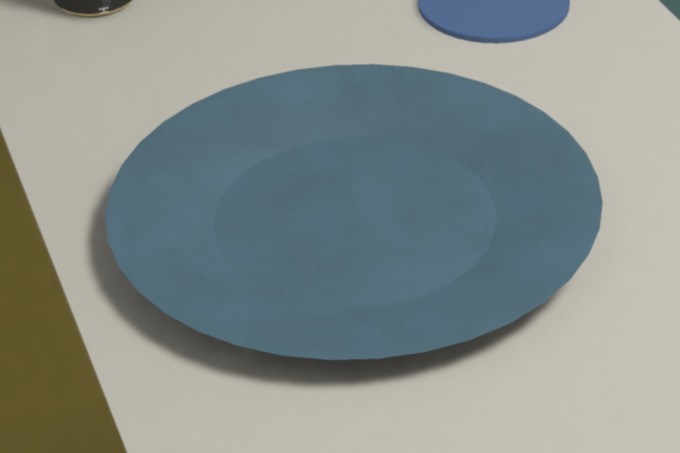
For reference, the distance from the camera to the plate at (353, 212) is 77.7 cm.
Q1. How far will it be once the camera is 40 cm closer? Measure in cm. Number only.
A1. 37.7

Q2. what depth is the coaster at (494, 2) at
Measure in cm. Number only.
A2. 91.6

